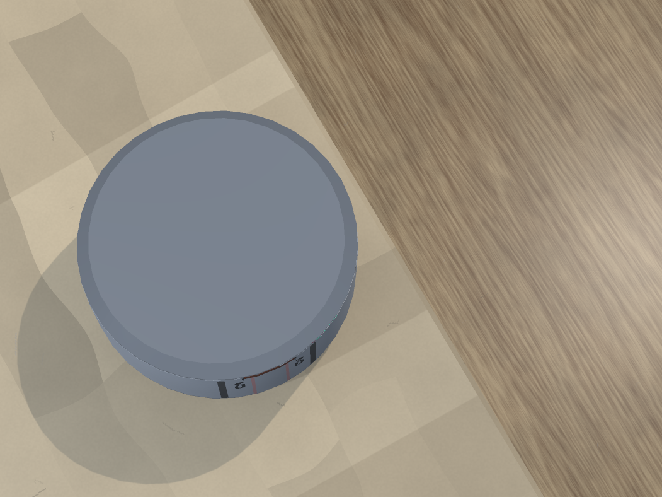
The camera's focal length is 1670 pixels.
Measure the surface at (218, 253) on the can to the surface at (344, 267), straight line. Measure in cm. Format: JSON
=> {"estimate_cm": 3.8}
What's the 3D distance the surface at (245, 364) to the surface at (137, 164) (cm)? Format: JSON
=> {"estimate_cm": 7}
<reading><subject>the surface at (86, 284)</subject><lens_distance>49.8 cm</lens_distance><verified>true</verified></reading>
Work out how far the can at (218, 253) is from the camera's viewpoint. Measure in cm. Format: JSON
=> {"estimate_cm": 49.8}
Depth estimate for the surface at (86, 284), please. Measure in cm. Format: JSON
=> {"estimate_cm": 49.8}
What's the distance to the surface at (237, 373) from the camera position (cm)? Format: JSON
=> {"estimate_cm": 49.1}
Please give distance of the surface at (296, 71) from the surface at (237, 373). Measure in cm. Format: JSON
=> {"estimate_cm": 98.3}
